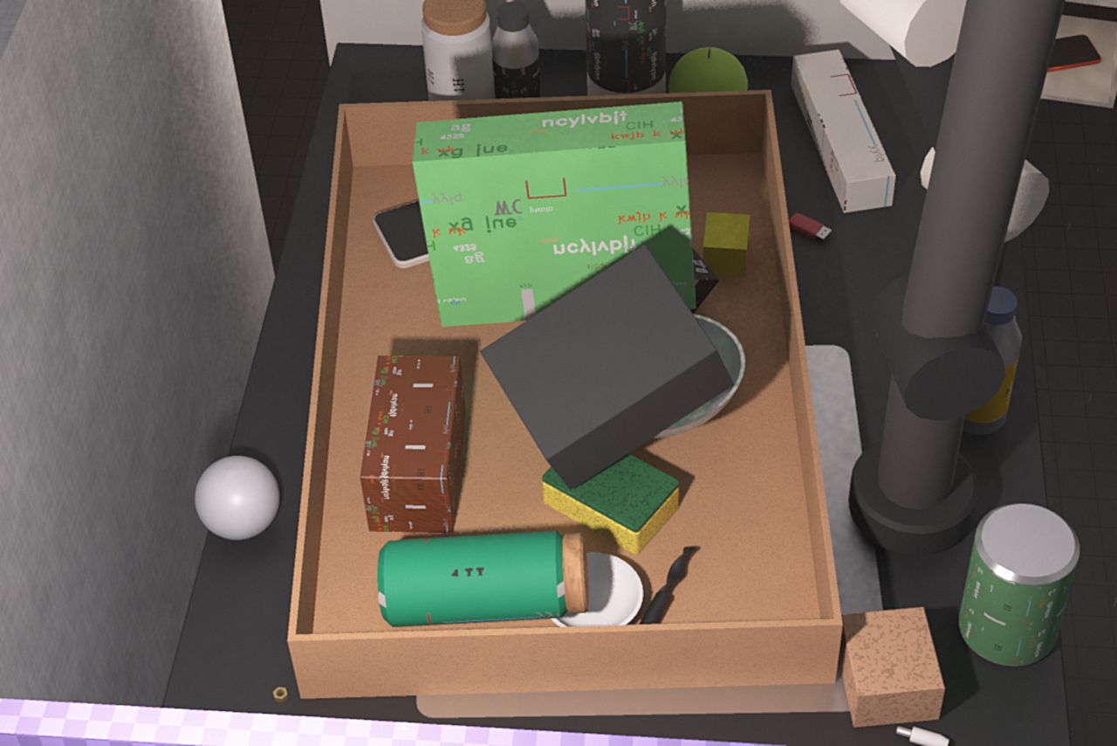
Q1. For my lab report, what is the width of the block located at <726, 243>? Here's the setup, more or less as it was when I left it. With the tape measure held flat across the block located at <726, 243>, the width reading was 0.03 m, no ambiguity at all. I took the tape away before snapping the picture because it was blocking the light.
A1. 0.03 m

